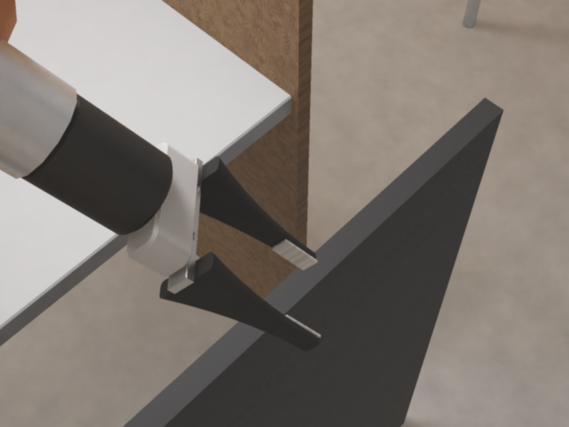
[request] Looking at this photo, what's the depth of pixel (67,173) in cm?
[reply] Roughly 41.9 centimeters
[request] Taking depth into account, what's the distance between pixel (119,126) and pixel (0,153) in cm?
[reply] Roughly 6.2 centimeters
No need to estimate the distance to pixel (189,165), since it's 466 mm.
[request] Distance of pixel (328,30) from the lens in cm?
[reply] Roughly 178.5 centimeters
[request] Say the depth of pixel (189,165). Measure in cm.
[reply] 46.6 centimeters
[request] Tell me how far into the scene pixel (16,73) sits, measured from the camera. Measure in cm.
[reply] Roughly 37.7 centimeters
